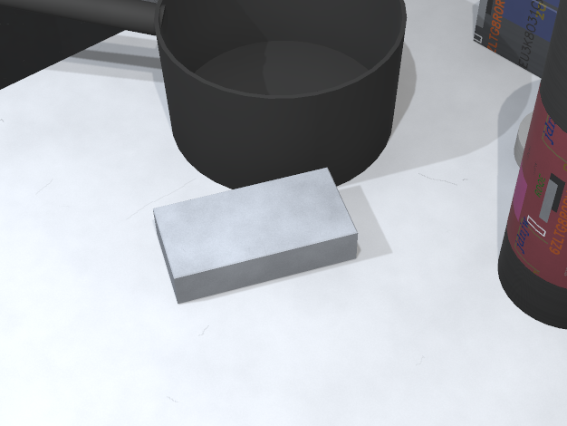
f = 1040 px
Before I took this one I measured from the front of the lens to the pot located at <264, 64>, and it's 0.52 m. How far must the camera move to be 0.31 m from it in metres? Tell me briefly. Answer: Going by the figure you gave, it's 0.21 m.
